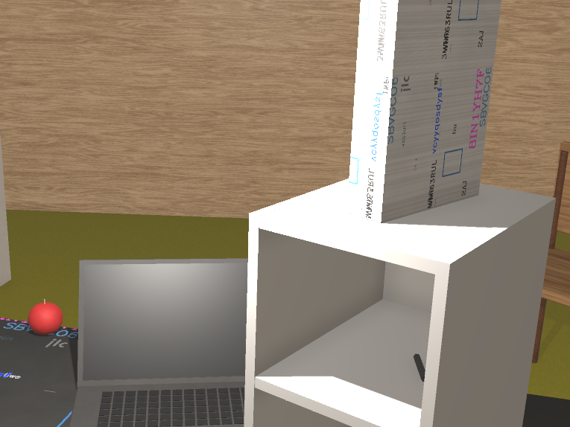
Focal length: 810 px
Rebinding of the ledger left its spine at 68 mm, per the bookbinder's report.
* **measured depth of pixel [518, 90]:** 4467 mm
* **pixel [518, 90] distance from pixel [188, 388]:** 3582 mm
